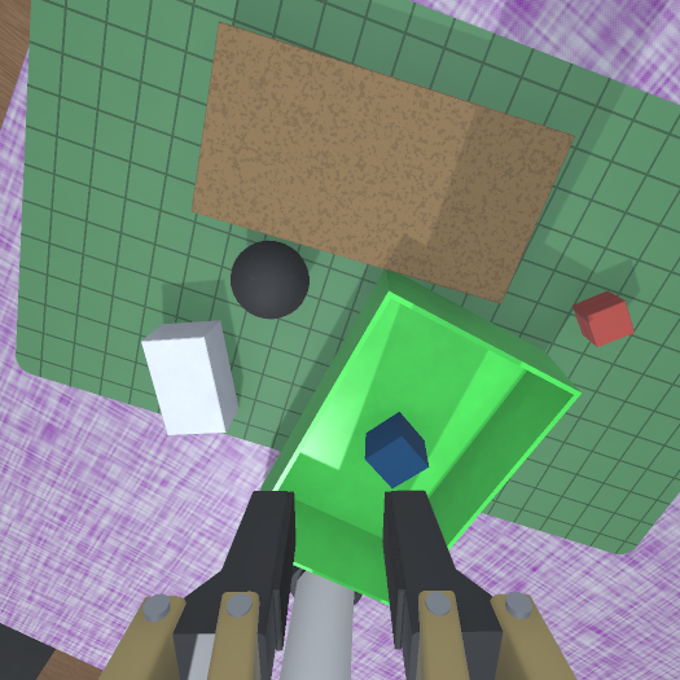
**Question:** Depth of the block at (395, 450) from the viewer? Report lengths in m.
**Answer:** 0.413 metres

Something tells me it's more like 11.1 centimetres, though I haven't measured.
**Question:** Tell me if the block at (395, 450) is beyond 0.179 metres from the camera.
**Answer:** yes

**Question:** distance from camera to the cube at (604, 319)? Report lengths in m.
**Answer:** 0.367 metres

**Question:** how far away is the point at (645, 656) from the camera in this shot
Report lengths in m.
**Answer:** 0.56 metres

